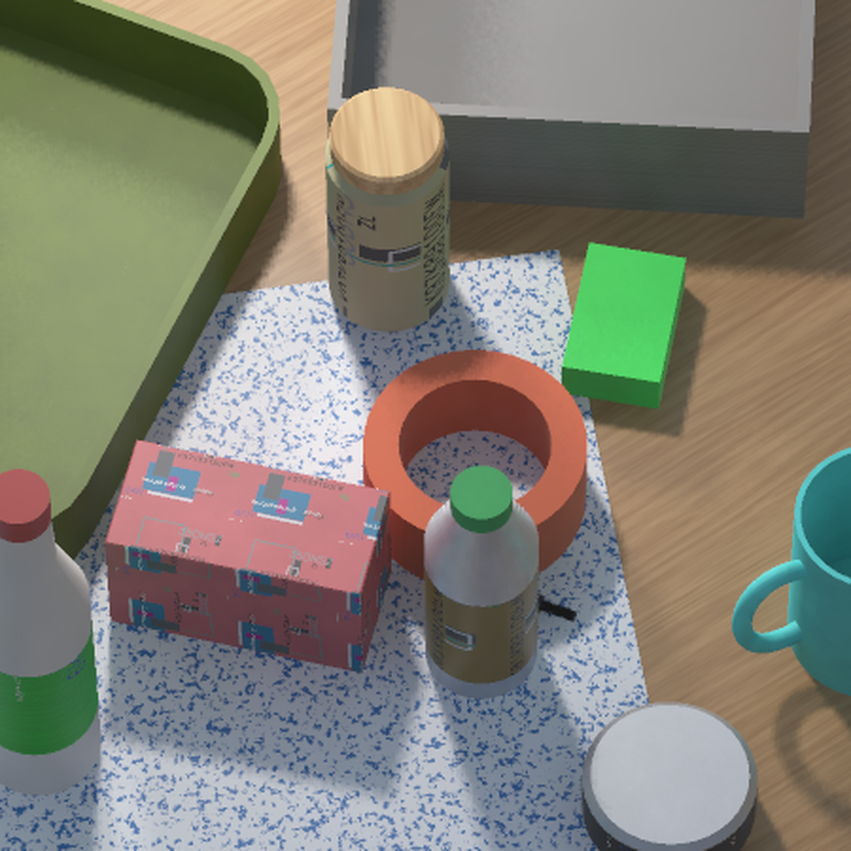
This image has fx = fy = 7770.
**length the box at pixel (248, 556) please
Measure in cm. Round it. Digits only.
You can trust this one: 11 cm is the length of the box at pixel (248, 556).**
11

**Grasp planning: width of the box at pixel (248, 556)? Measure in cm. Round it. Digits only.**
7

